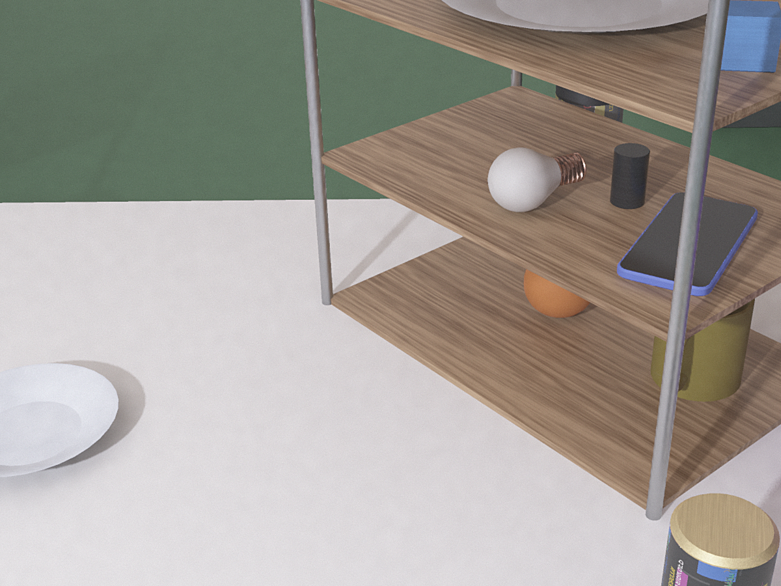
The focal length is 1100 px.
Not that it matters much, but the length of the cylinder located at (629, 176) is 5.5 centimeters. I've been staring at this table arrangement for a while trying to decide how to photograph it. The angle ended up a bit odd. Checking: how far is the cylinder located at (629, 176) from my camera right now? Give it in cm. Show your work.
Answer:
Real size = 5.5 cm, as given
Edge pixels: (626, 208), (632, 143)
Size in pixels = √((632 - 626)² + (208 - 143)²) = 65 px
Distance from the camera = focal length × real size / size in pixels = 1100 × 5.5 / 65 = 93.1 cm
